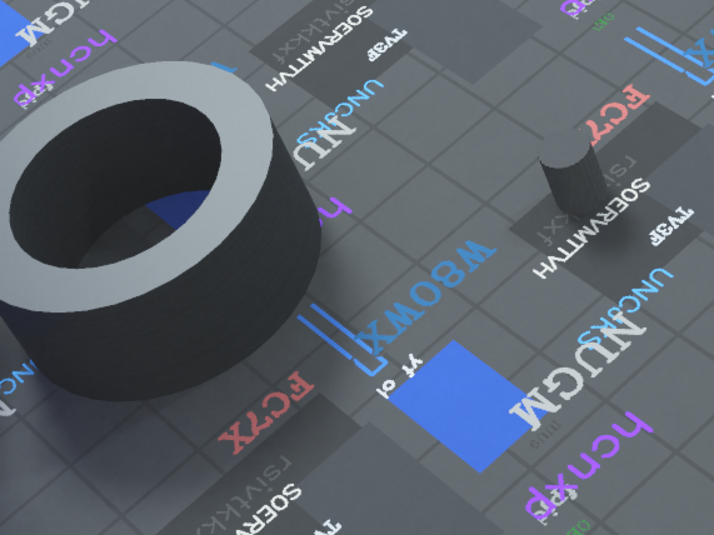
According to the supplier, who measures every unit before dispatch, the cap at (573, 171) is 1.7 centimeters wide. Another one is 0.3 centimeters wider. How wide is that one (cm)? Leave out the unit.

2

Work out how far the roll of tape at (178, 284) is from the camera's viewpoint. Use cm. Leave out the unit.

71.7

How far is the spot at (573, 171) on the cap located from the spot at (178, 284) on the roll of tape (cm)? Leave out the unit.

13.1

